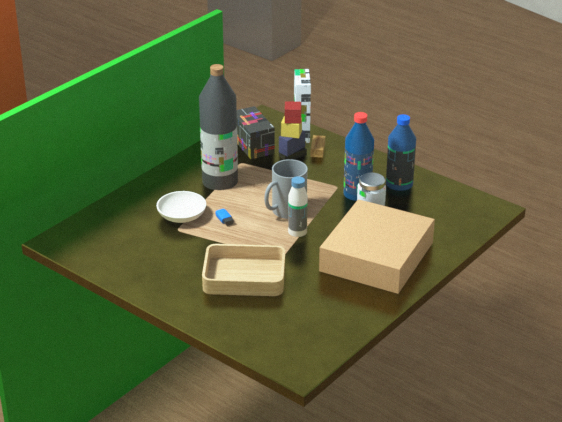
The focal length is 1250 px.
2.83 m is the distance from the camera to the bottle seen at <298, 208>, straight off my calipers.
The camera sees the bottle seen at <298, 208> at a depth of 2.83 m.
